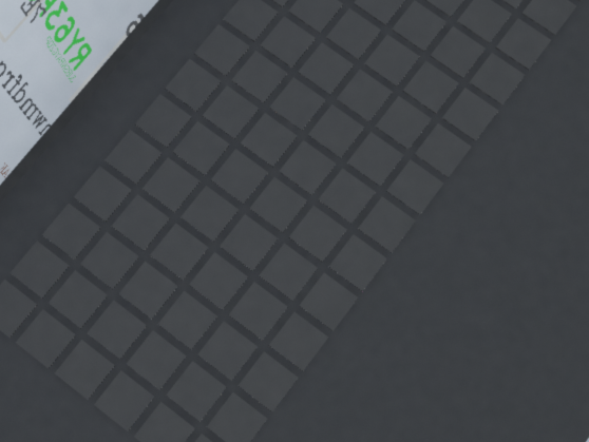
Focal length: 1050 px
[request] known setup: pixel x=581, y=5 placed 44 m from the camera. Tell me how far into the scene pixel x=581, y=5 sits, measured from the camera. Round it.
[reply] I think there's been a mix-up: it looks like 44 cm, not 44 m.
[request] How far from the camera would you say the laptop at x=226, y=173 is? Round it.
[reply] around 41 cm
